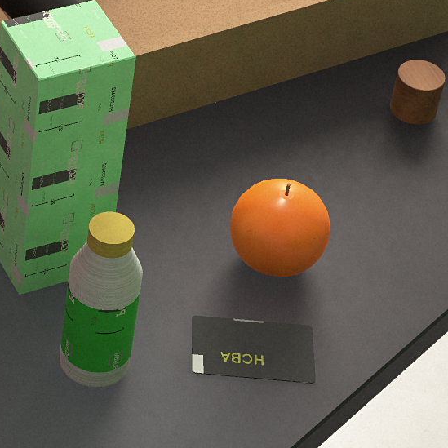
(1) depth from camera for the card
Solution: 1.47 m
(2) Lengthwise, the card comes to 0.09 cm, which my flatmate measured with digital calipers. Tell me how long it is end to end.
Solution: Roughly 0.09 m. The 0.09 cm figure must have the wrong number or unit.
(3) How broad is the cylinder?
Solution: 0.04 m
